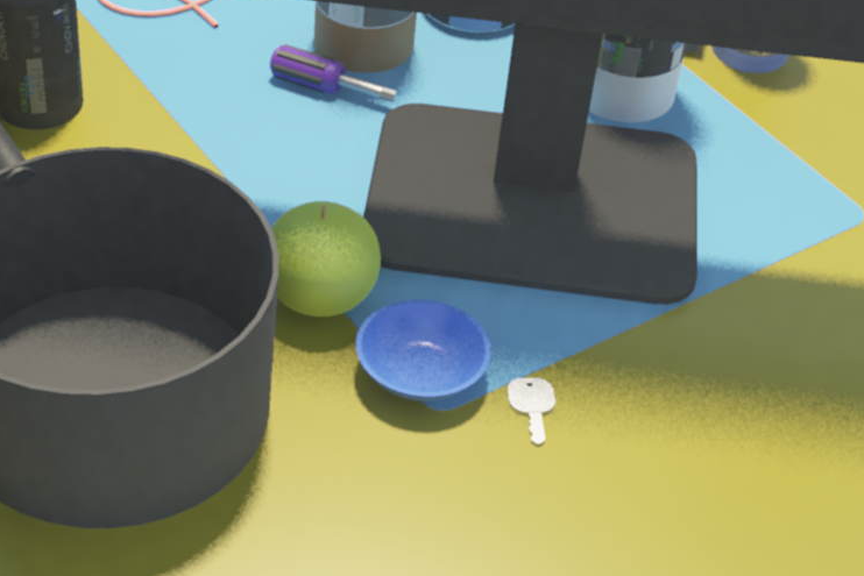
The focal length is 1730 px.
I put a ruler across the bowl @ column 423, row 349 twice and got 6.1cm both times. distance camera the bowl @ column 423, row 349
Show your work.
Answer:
Real size = 6.1 cm (from the question)
Edges: (356, 349), (489, 349)
Size in pixels = 489 − 356 = 133 px
Distance = focal length × real size / size in pixels = 1730 × 6.1 / 133 = 79.3 cm
